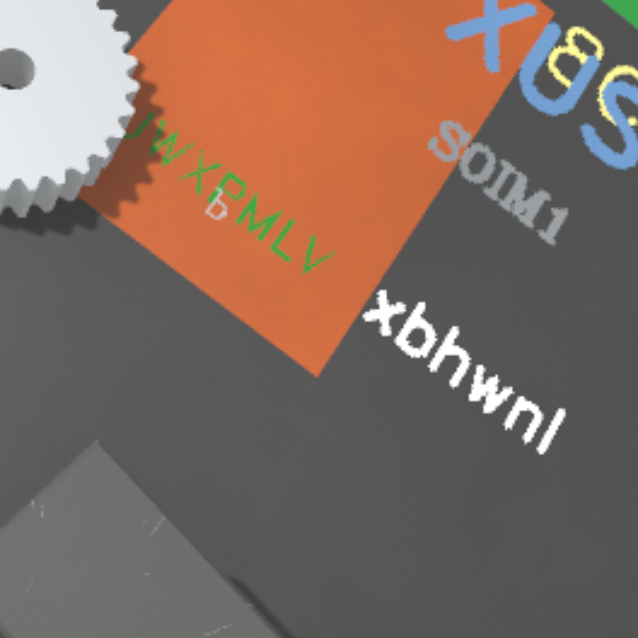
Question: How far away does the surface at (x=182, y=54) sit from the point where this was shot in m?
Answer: about 0.29 meters

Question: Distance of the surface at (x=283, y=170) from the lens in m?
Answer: about 0.292 meters

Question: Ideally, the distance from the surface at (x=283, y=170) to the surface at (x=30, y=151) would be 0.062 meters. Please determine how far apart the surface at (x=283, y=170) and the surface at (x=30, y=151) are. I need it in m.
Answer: about 0.065 meters

